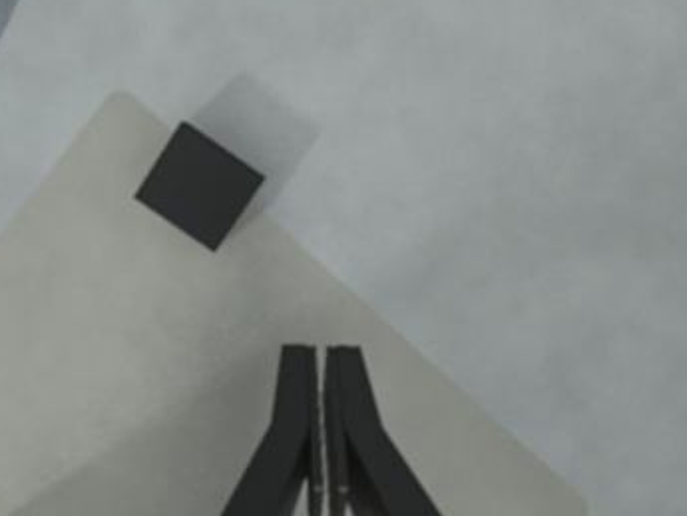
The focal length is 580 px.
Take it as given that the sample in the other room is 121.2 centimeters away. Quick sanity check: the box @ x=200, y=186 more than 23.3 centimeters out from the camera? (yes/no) Yes.
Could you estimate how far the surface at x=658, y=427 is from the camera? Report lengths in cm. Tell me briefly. 43.7 centimeters, roughly.
